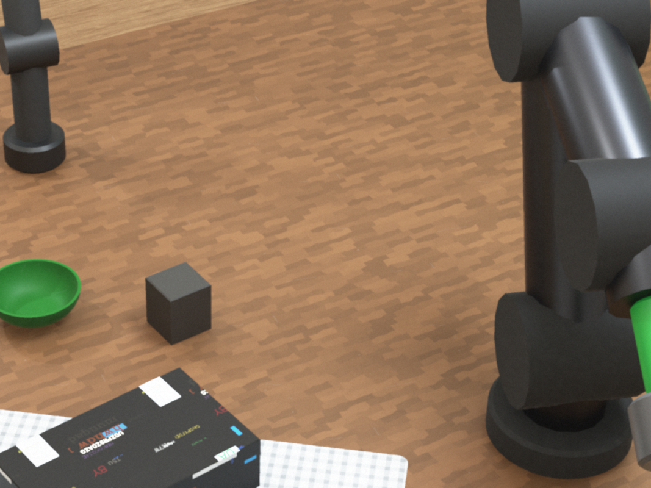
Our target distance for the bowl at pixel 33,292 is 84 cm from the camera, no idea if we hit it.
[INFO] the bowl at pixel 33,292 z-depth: 176 cm
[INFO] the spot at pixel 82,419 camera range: 153 cm
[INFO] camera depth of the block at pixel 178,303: 169 cm
